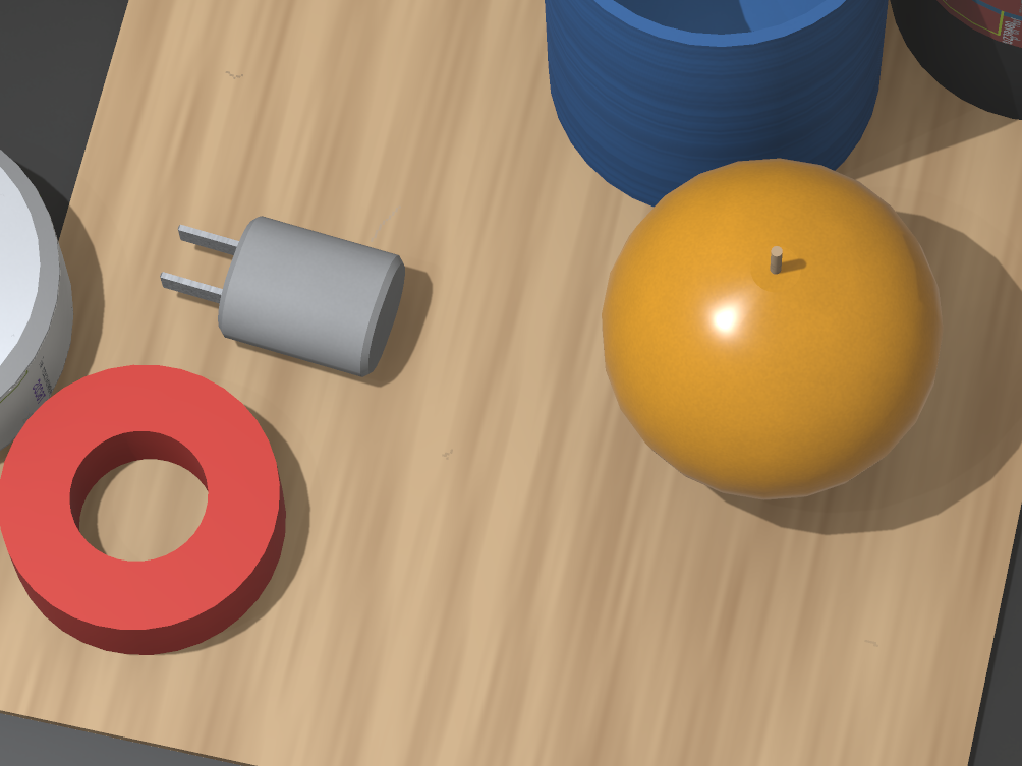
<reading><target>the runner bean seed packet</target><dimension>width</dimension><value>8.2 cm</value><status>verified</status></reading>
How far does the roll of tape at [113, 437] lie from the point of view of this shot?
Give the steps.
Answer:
True size ≈ 6.4 cm
Opposite edges: (9, 554), (276, 465)
Apparent size = √((276 − 9)² + (554 − 465)²) = 281 px
Focal length ≈ 4550 px
Distance from the camera = focal length × true size ÷ apparent size = 4550 × 6.4 ÷ 281 = 103.6 cm
